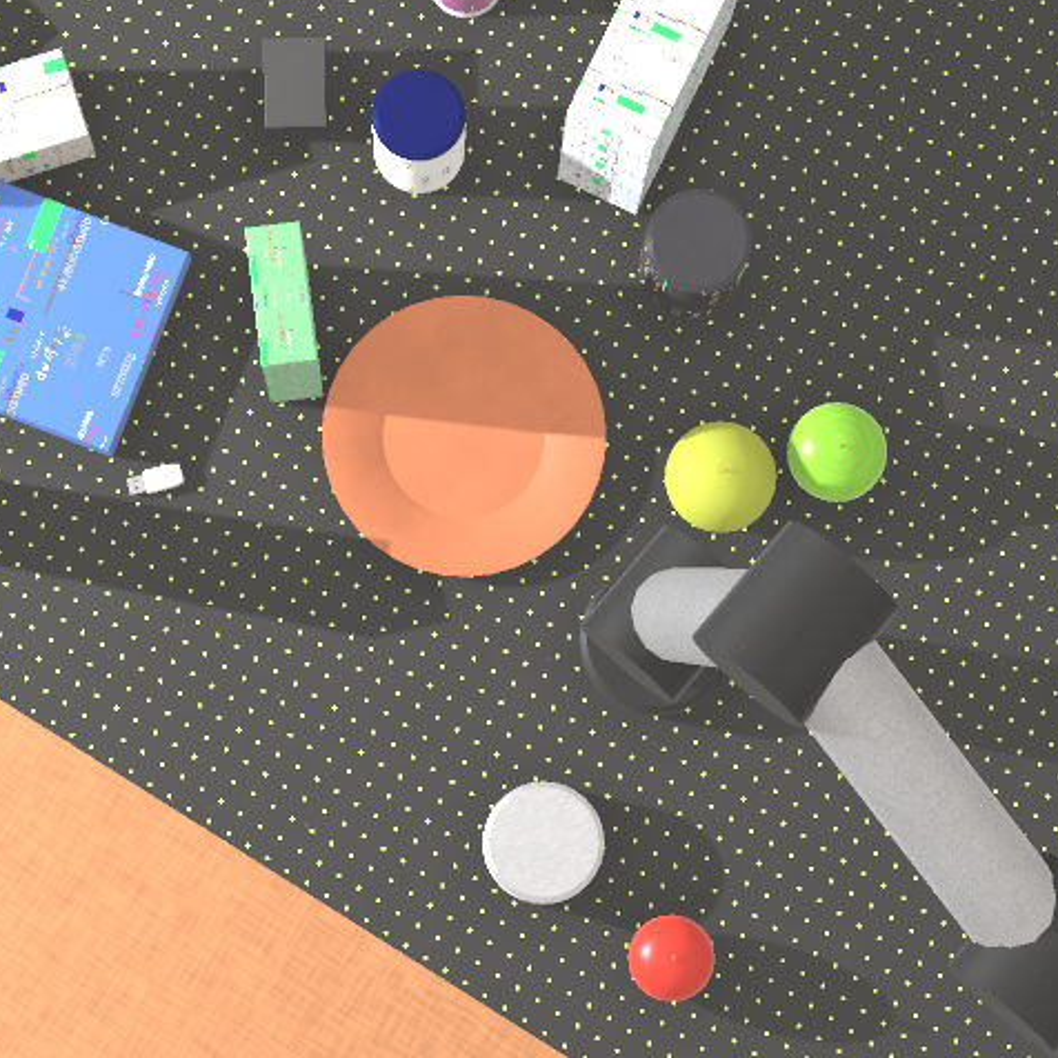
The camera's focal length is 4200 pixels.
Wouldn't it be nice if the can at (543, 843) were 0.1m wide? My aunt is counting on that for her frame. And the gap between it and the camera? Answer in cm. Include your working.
Real size: about 8.4 cm
Endpoints: (483, 843), (603, 843)
Size in the image = 603 - 483 = 120 px
Distance = focal length * real size / size in the image = 4200 * 8.4 / 120 = 294.0 cm
